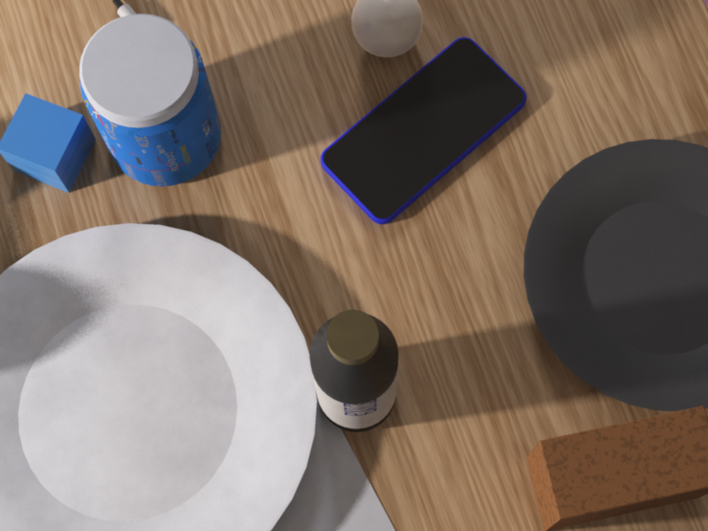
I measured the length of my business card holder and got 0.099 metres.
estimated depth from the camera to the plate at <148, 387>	0.927 metres
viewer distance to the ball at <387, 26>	0.955 metres
